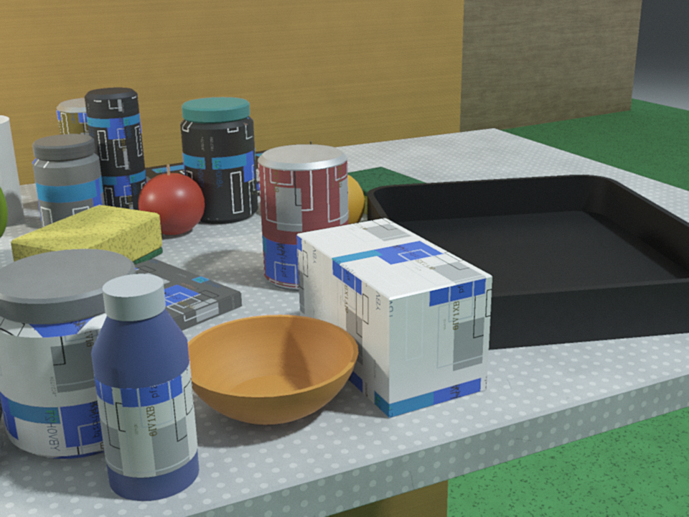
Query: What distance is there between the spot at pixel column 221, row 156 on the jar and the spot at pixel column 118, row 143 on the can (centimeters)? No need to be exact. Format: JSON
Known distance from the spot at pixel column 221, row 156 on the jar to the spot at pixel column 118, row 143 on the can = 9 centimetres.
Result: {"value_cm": 9}
